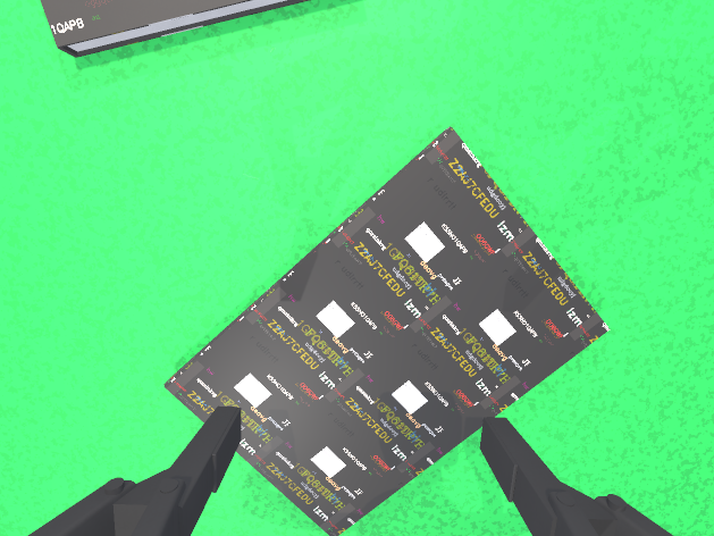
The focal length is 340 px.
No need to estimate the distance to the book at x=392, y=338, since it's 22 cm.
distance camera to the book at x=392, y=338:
22 cm.
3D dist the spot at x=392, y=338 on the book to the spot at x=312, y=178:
11 cm.
